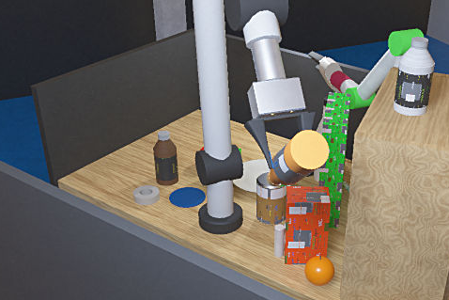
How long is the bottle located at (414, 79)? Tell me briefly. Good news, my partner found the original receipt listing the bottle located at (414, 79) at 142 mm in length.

The longest visible dimension of the bottle located at (414, 79) is 142 mm.

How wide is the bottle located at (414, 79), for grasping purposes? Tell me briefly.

The span of the bottle located at (414, 79) from edge to edge is 62 mm.

